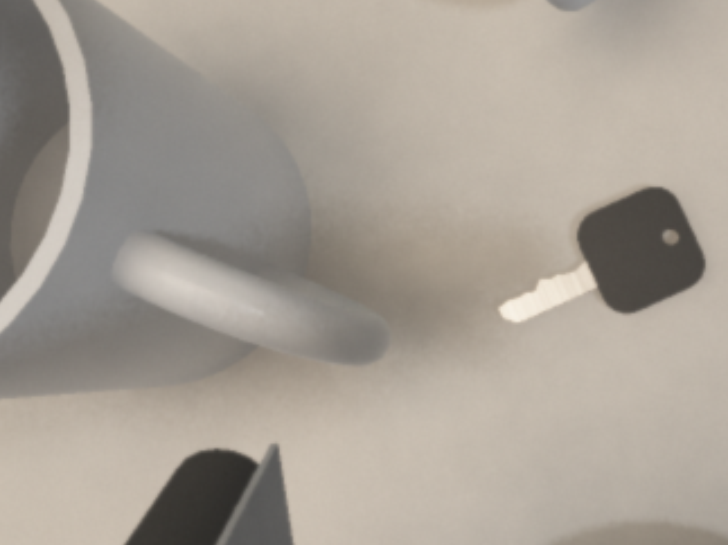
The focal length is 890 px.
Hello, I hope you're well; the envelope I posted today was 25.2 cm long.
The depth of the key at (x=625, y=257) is 20.5 cm.
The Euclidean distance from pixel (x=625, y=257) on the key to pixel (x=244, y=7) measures 11.6 cm.
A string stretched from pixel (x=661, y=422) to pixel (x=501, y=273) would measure 5.3 cm.
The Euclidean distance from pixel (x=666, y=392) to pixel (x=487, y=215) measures 6.1 cm.
